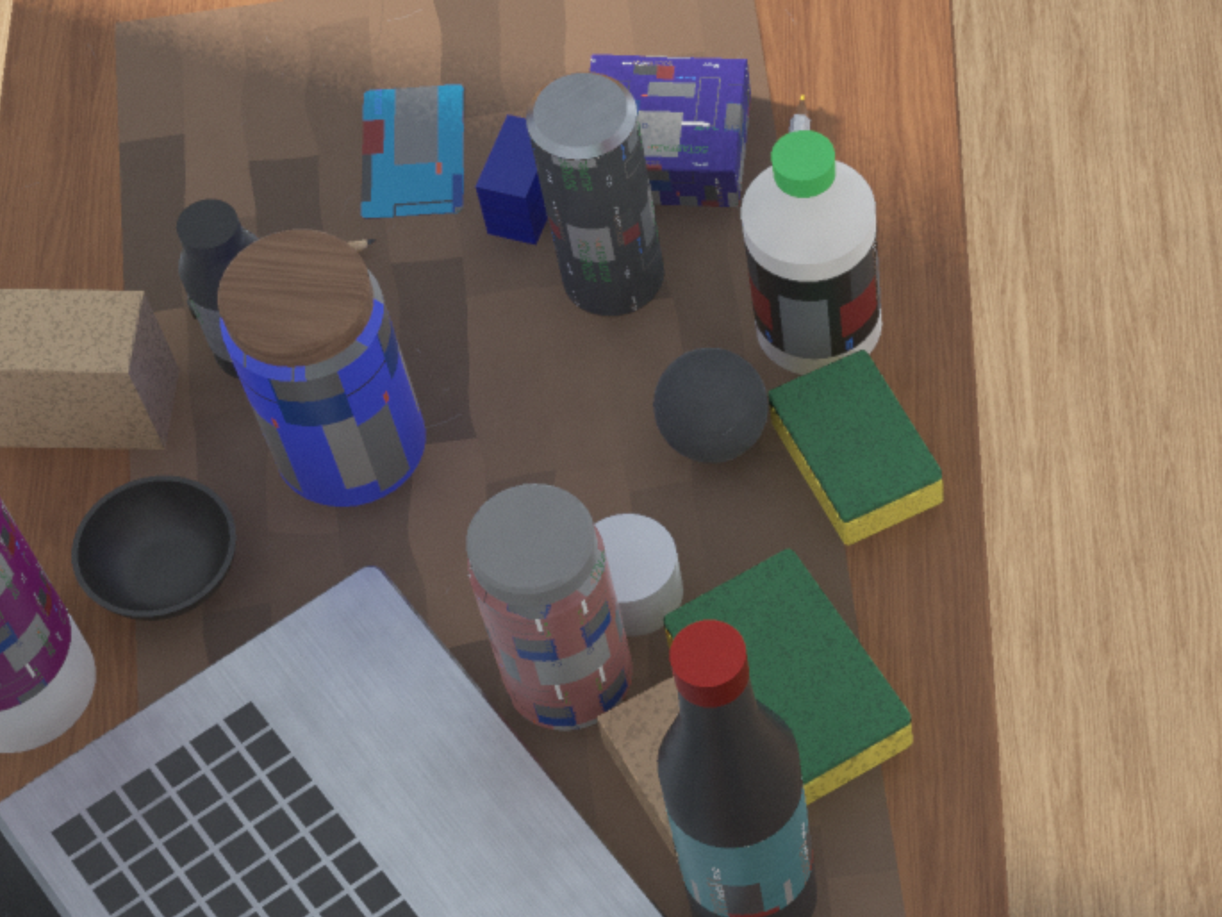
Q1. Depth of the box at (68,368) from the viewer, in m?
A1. 1.36

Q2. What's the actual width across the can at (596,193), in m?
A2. 0.05

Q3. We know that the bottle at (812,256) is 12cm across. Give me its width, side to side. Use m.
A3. 0.12

